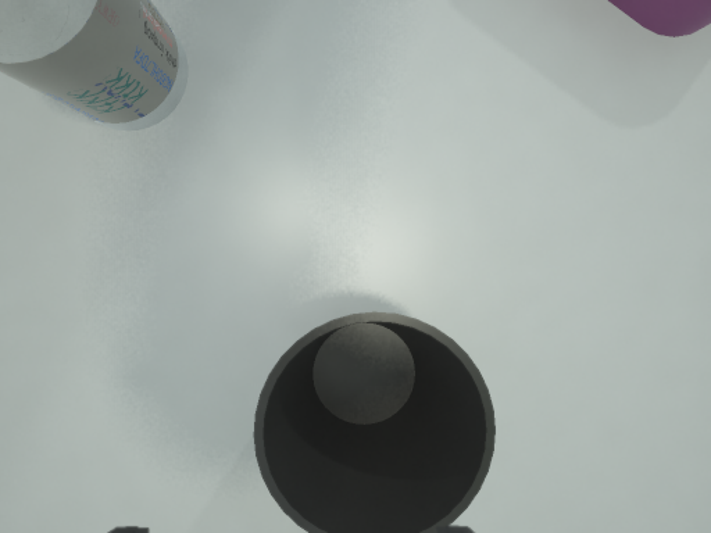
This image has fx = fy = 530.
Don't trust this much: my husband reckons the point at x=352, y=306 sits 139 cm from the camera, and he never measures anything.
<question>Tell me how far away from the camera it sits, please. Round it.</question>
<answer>Along the camera's viewing axis, the point at x=352, y=306 is 25 cm out.</answer>
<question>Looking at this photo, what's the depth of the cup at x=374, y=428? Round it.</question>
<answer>The range from the camera to the cup at x=374, y=428 is 25 cm.</answer>
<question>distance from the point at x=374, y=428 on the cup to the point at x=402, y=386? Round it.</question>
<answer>The straight-line distance between the point at x=374, y=428 on the cup and the point at x=402, y=386 is 2 cm.</answer>
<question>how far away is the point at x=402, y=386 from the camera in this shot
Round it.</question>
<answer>Along the camera's viewing axis, the point at x=402, y=386 is 25 cm out.</answer>
